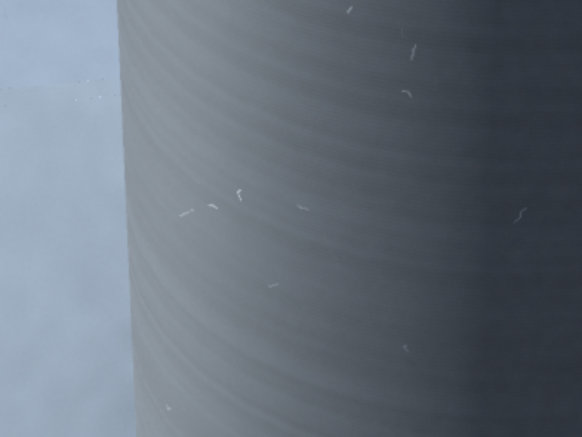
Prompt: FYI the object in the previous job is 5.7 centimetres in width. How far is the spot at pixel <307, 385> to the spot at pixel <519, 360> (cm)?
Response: roughly 2.3 centimetres

